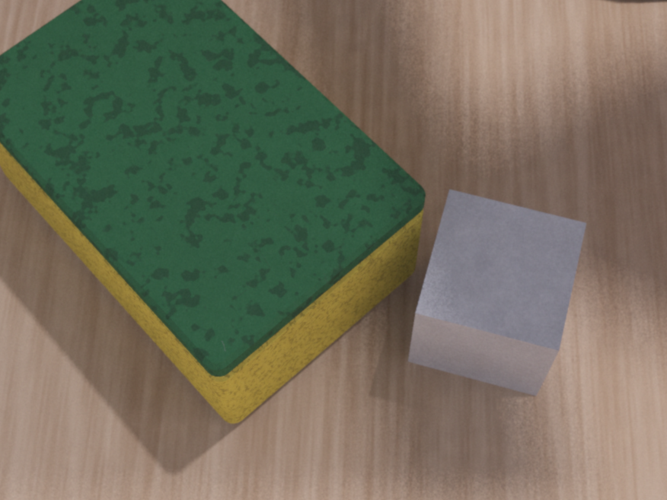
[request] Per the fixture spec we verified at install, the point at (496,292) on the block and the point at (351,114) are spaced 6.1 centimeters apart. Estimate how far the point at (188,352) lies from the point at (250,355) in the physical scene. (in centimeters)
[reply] Taking depth into account, the point at (250,355) and the point at (188,352) are 1 centimeter apart.
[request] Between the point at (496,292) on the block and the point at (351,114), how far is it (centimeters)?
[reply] The straight-line distance between the point at (496,292) on the block and the point at (351,114) is 6.1 centimeters.
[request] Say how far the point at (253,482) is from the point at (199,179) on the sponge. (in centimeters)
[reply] Measured in 3D, the distance from the point at (199,179) on the sponge to the point at (253,482) is 5.5 centimeters.
